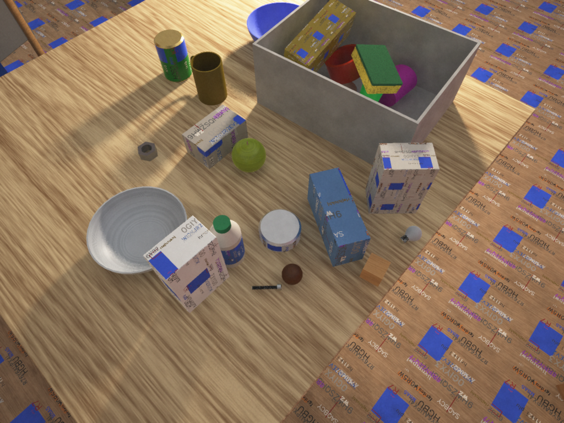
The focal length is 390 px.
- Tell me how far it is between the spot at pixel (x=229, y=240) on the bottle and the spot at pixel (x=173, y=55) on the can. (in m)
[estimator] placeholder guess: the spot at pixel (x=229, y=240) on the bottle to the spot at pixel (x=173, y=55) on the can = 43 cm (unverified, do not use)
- Roughly 0.552 metres in a straight line.
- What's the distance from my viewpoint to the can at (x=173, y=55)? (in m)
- Its depth is about 0.969 metres.
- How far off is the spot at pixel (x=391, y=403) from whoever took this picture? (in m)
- Looks like 1.37 metres.
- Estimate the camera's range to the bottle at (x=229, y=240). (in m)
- 0.684 metres, roughly.
